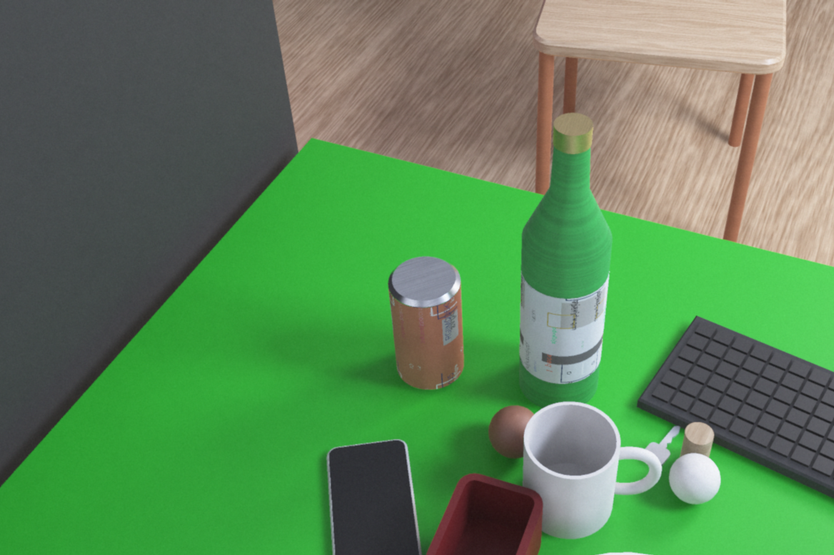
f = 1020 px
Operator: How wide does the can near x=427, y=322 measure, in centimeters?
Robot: About 6.3 centimeters across.
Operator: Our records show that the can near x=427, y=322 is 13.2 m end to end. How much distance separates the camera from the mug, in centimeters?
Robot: Roughly 90 centimeters from the viewpoint.
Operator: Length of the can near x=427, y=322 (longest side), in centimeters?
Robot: Roughly 13.2 centimeters. The 13.2 m figure must have the wrong number or unit.
